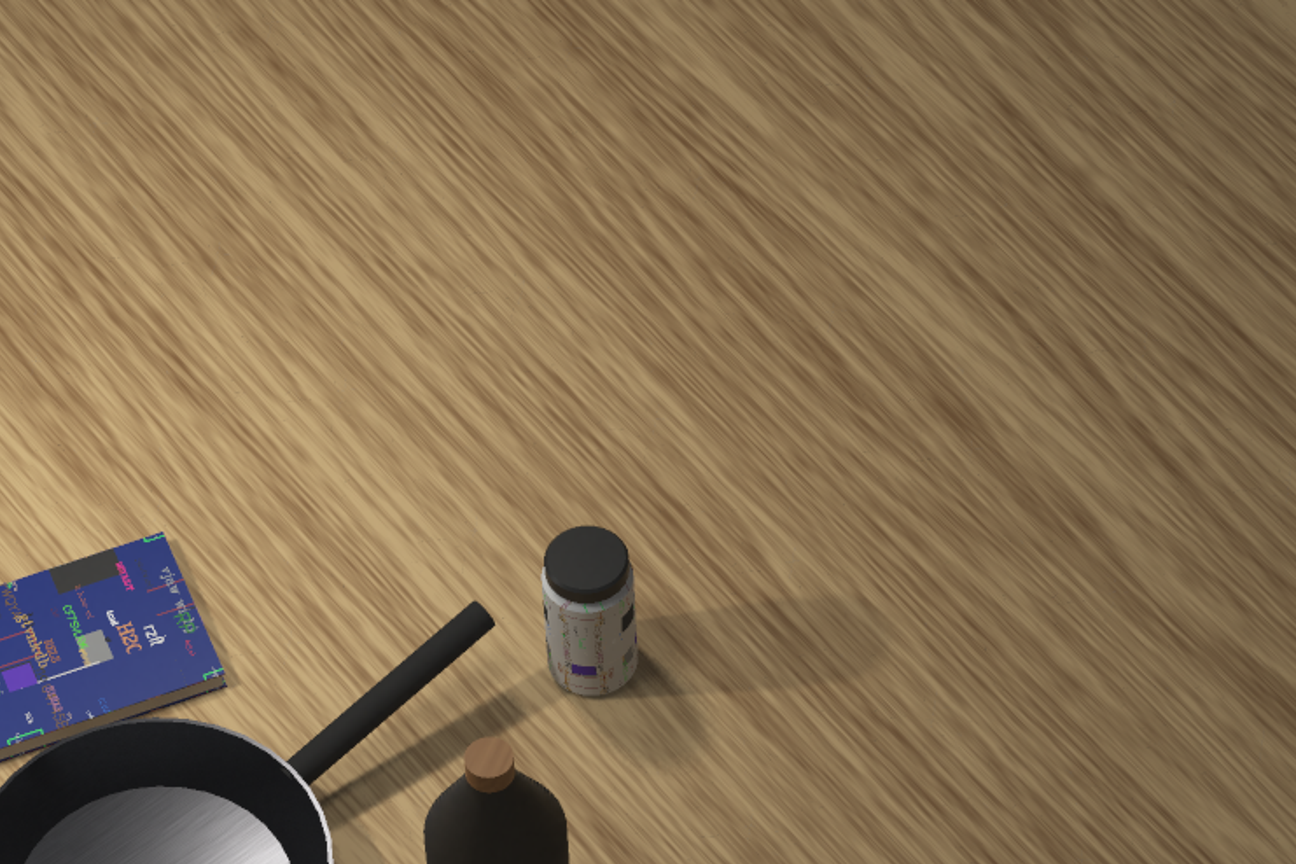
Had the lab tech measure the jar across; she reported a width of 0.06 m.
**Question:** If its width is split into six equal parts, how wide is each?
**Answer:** 0.01 m.

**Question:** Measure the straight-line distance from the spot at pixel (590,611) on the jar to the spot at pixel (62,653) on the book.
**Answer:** 0.38 m.

